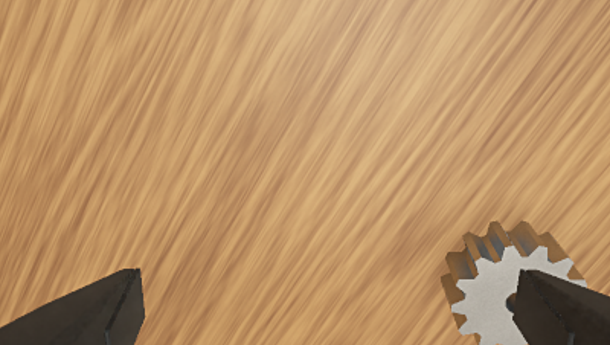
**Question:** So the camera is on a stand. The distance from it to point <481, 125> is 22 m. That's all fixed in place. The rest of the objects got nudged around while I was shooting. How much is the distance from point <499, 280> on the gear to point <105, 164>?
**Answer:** Roughly 16.4cm in a straight line.

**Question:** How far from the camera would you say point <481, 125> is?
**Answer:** Roughly 22.2cm. The 22 m figure must have the wrong number or unit.

